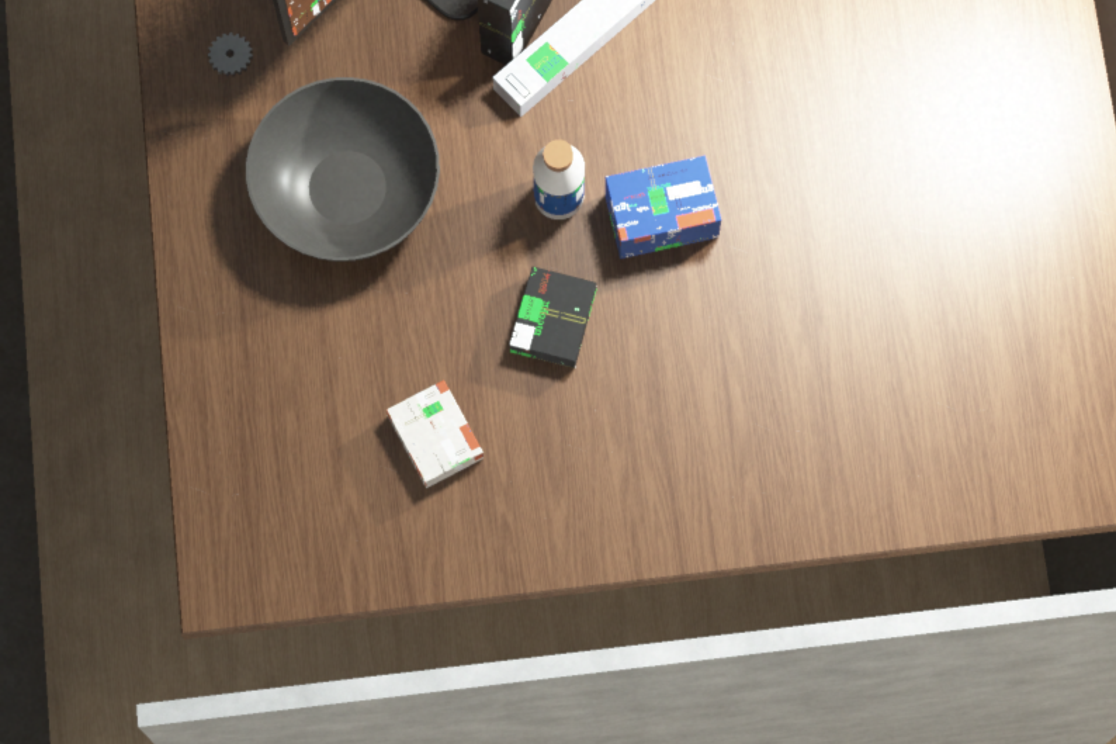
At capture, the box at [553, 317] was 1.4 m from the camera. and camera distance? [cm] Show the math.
Distance from the camera ≈ 140.0 cm (as stated)
There's nothing to calculate: the depth is 140.0 cm.
